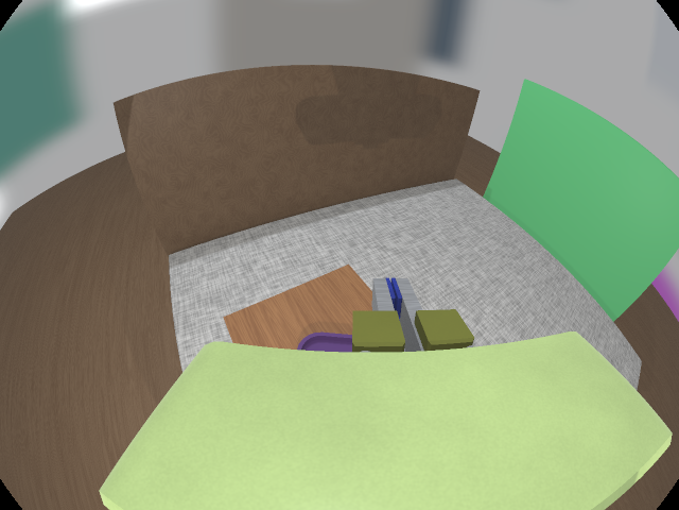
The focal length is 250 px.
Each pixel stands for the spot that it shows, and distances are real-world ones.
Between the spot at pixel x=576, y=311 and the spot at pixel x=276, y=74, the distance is 96.3 centimeters.
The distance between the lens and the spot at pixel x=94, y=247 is 139.6 centimeters.
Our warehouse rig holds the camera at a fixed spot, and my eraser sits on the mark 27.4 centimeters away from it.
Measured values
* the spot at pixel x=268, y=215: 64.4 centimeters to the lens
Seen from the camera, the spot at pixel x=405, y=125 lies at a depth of 66.2 centimeters.
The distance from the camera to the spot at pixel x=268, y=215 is 64.4 centimeters.
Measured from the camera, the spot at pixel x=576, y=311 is 48.2 centimeters away.
